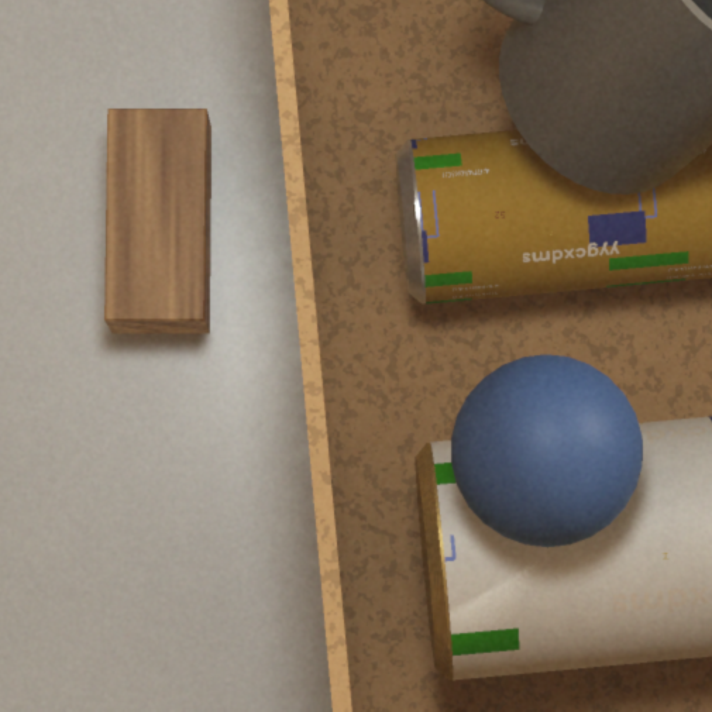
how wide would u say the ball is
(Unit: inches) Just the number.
2.2
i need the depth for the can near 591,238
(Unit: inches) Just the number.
40.6
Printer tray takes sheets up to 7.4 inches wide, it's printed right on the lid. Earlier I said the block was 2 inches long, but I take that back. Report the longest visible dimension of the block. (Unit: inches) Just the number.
2.8
